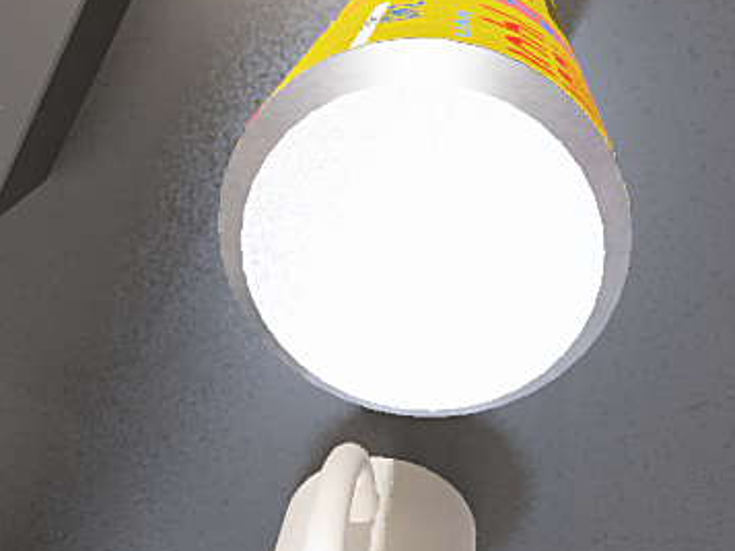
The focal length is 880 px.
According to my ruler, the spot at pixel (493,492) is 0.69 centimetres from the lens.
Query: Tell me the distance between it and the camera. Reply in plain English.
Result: About 29.4 centimetres, going by the photo. Is 0.69 centimetres a typo?
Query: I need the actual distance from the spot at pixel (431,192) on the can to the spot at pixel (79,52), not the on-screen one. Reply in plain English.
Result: Roughly 14.2 centimetres.
